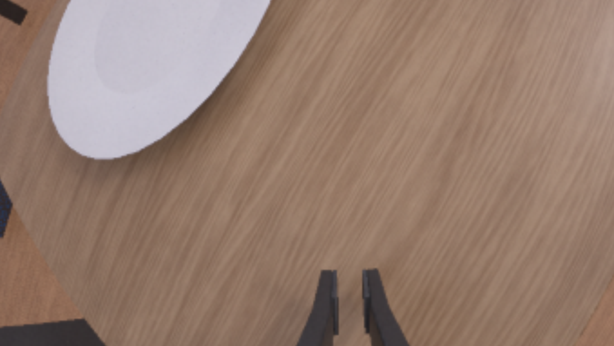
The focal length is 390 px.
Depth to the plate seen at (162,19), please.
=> Roughly 249 millimetres from the viewpoint.
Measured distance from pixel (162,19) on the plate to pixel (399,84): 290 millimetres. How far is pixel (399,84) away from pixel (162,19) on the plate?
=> It's 290 millimetres.
